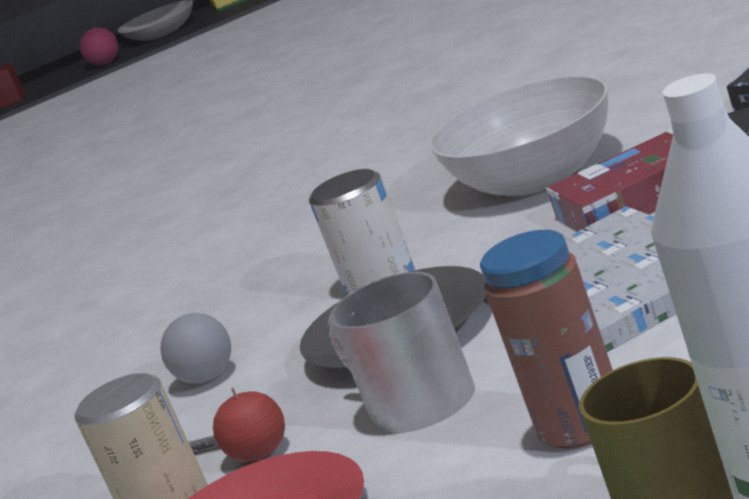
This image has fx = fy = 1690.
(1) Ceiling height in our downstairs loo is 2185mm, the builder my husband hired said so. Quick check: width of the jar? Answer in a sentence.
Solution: My estimate is 68mm.
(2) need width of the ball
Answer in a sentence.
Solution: I'd say 64mm.
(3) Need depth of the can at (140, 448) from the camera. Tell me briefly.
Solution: About 1330mm.
